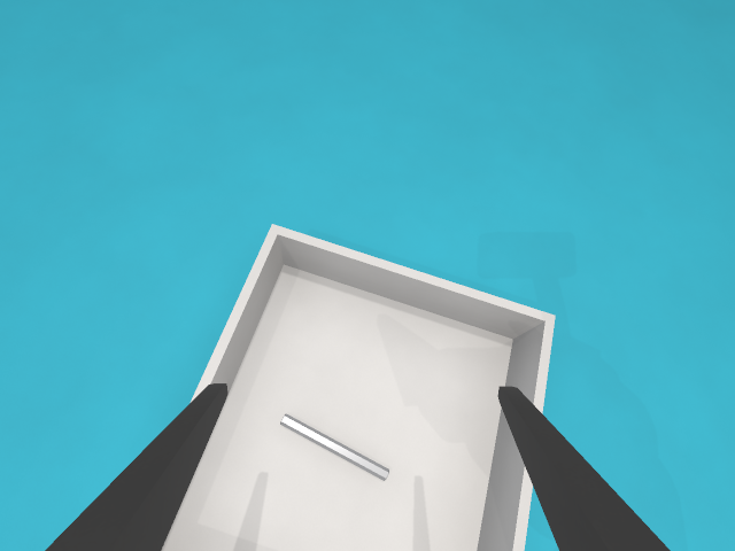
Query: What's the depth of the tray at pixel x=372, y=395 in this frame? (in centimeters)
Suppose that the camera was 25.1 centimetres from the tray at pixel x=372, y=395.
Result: 25.1 centimeters
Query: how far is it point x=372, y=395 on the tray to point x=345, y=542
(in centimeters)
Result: 7.6 centimeters
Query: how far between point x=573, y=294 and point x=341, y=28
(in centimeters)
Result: 29.1 centimeters
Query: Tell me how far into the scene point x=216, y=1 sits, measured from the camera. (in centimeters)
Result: 36.4 centimeters
